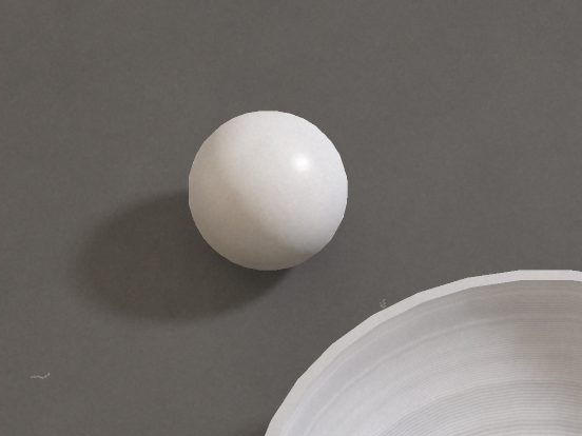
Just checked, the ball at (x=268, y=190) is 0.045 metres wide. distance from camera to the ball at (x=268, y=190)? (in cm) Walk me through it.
Real size = 4.5 cm (given)
Endpoints: (211, 246), (324, 133)
Size in the image = sqrt((324 - 211)^2 + (246 - 133)^2) = 160 px
Focal length: about 2370 px
Distance = focal length * real size / size in the image = 2370 * 4.5 / 160 = 66.7 cm
